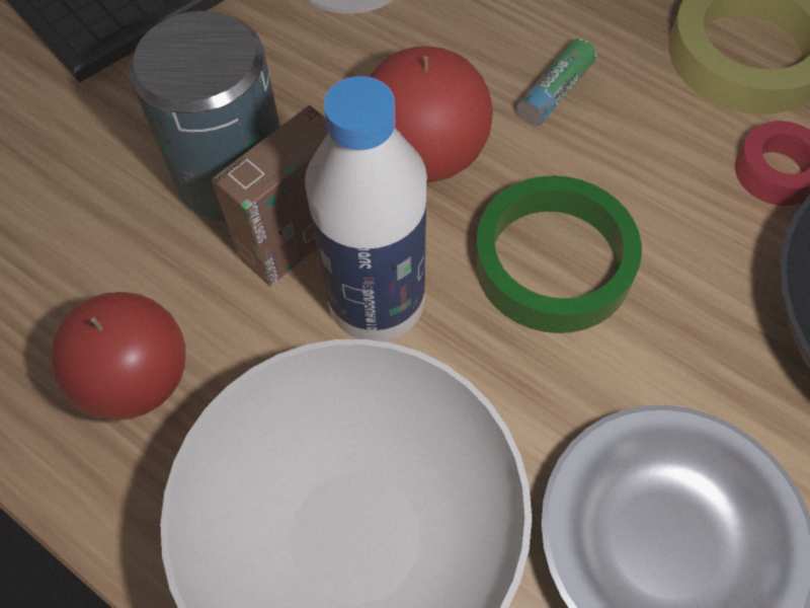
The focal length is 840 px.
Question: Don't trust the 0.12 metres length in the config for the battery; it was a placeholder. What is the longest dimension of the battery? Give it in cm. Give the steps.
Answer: Distance ≈ 57.1 cm
Edge pixels: (523, 120), (589, 42)
Span in the image = √((589 − 523)² + (120 − 42)²) = 102 px
True span = distance × span in the image ÷ focal length = 57.1 × 102 ÷ 840 = 6.9 cm
